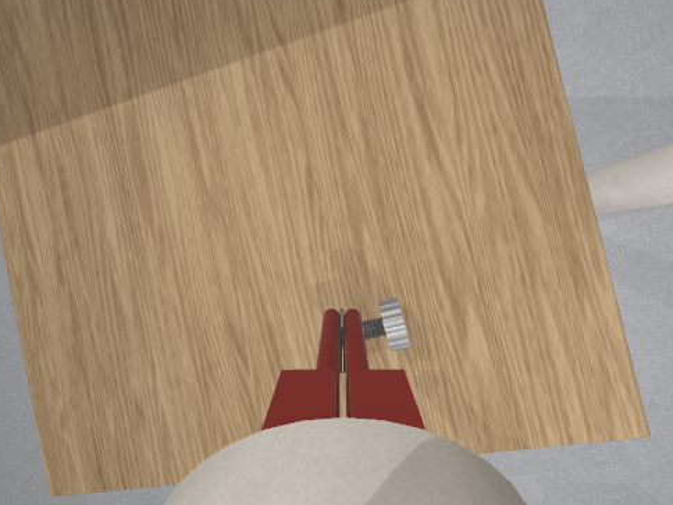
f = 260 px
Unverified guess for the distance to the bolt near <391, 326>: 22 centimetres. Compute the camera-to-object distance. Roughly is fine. 23 centimetres.
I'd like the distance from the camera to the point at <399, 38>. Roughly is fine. 27 centimetres.
